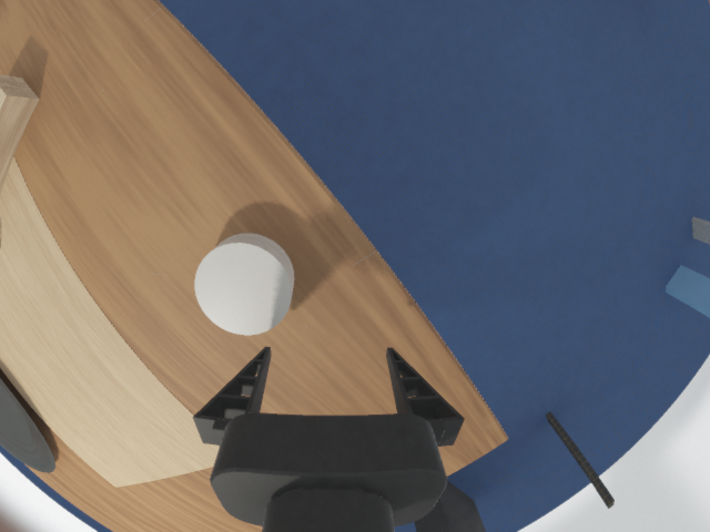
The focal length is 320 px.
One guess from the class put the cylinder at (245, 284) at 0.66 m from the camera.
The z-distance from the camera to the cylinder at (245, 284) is 0.159 m.
